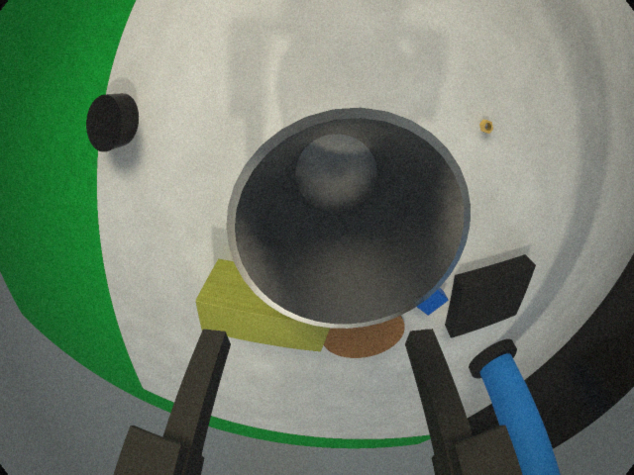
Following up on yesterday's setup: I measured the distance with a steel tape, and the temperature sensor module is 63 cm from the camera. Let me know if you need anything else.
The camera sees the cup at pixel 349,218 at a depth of 16.5 cm.
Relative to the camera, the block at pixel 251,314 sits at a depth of 15.8 cm.
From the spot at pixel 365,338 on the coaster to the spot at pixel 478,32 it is 30.7 cm.
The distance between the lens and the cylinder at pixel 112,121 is 11.7 cm.
